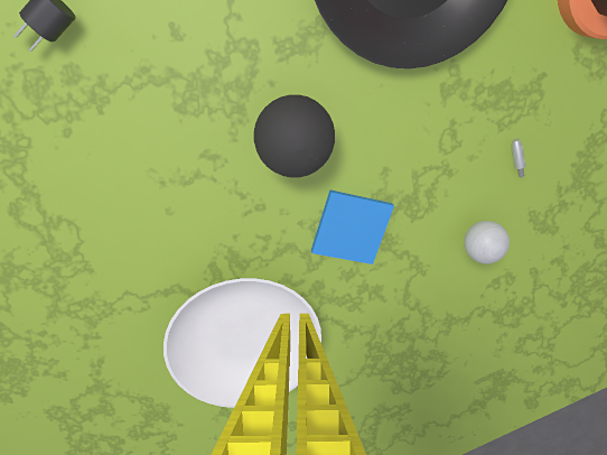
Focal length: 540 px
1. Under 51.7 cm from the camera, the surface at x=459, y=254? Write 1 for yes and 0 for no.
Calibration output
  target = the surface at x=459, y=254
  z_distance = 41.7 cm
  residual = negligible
1
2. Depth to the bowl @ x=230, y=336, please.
40.9 cm
